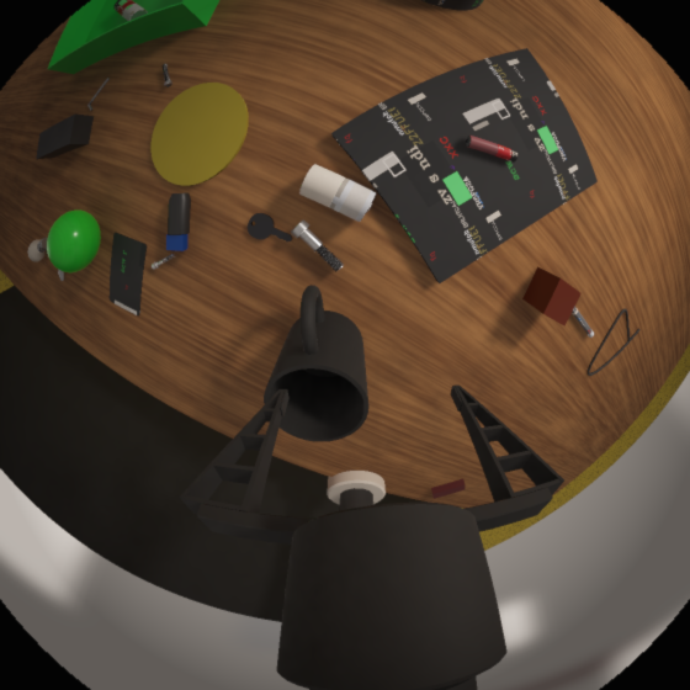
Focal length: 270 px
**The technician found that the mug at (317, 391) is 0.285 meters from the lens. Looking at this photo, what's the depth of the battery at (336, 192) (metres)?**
That's 0.189 meters.

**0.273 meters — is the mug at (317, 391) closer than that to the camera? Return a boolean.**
false

